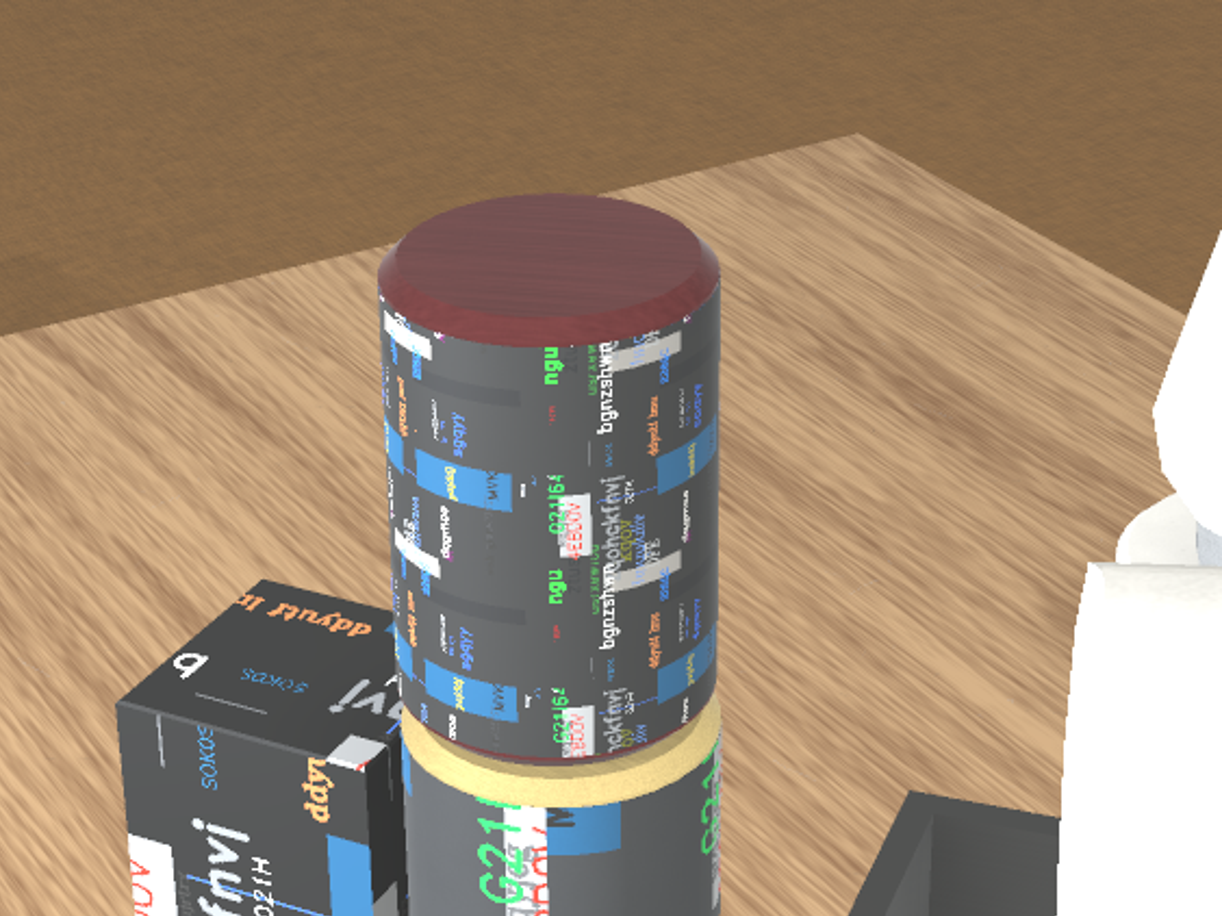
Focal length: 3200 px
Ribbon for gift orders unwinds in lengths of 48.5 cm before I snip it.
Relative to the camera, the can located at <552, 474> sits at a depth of 67.2 cm.
